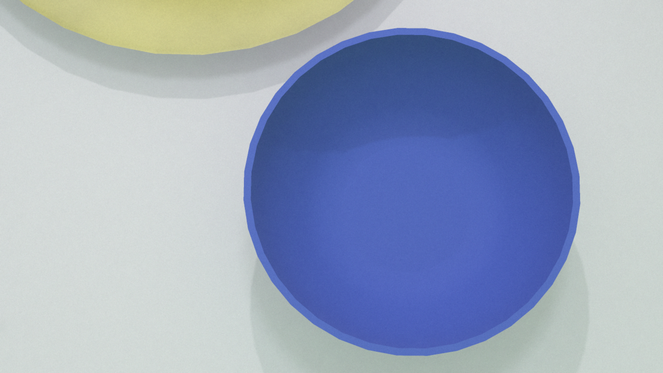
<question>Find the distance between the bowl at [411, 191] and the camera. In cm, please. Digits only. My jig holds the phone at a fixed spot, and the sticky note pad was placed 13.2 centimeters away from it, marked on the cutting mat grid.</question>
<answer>65.3</answer>
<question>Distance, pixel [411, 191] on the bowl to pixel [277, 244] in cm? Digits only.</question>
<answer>6.9</answer>
